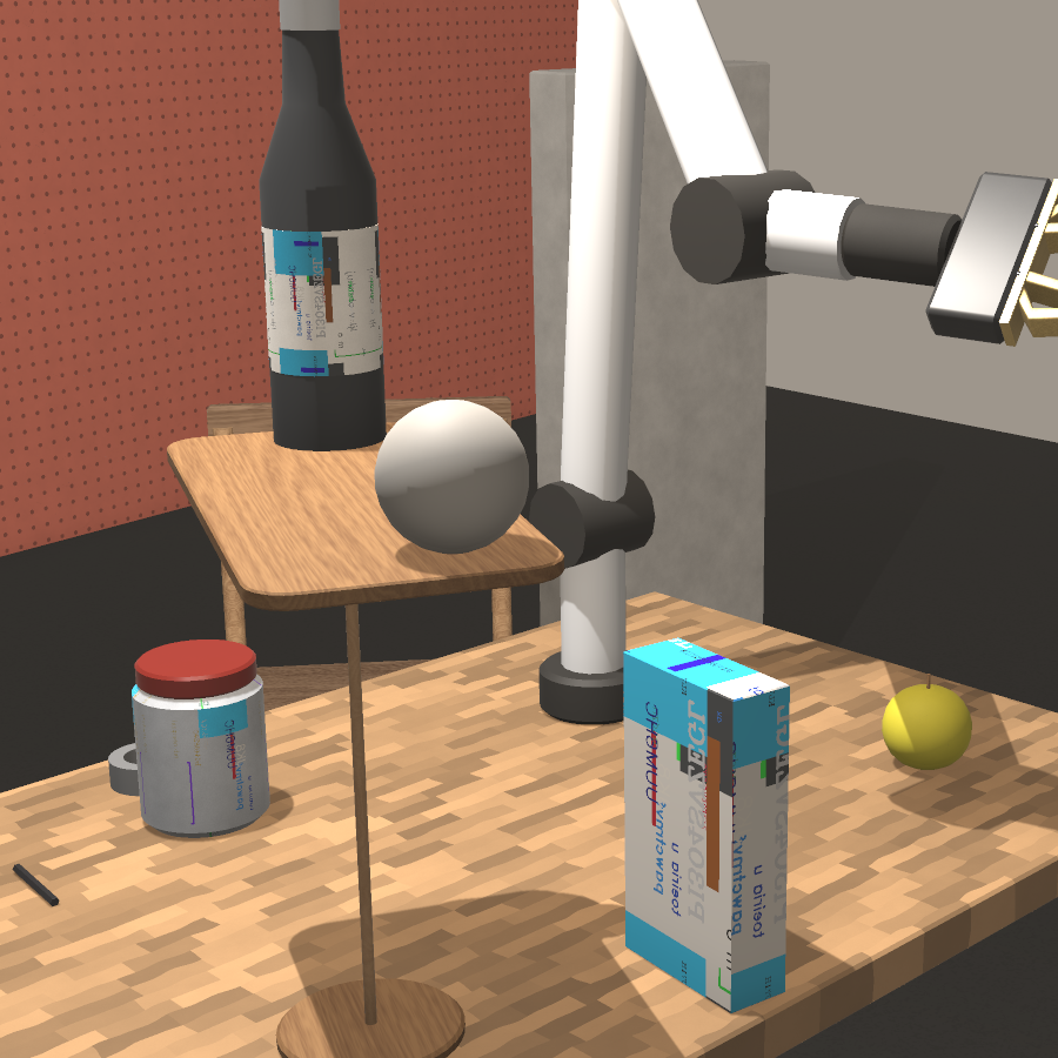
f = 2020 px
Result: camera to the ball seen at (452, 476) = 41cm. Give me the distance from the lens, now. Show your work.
Depth = 41.0 cm (from the question)
Answer: 41.0 cm
